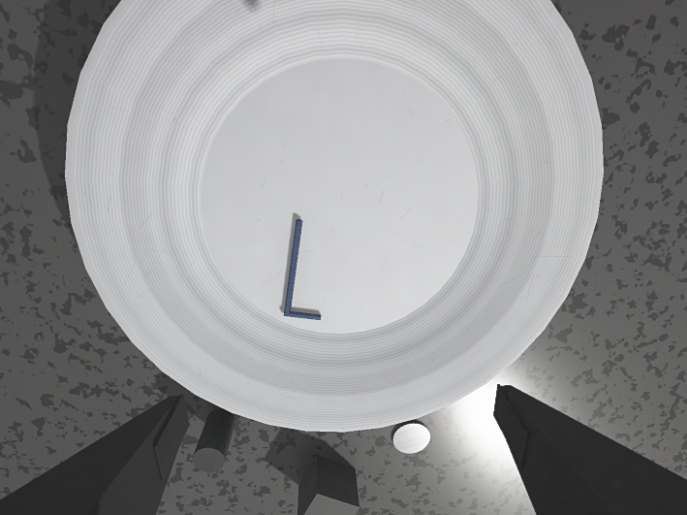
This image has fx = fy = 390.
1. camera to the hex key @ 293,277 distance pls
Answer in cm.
It's about 20.7 centimetres away.
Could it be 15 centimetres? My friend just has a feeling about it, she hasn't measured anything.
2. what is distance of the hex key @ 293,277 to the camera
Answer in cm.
20.7 centimetres from the camera.
